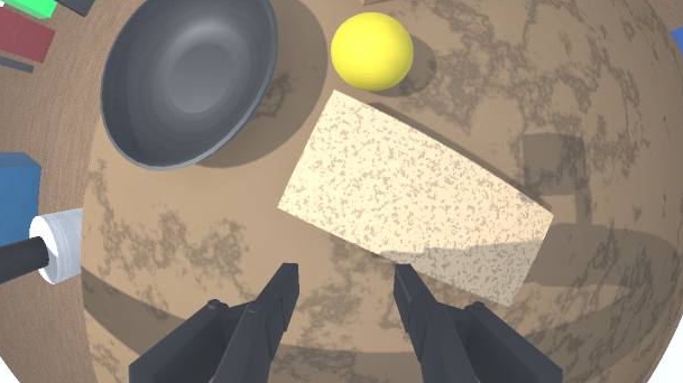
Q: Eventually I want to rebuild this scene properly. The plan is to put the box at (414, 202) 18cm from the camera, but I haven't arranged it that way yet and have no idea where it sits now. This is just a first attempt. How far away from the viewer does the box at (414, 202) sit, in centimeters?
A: 15.6 cm
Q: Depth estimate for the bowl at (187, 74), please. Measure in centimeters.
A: 19.1 cm
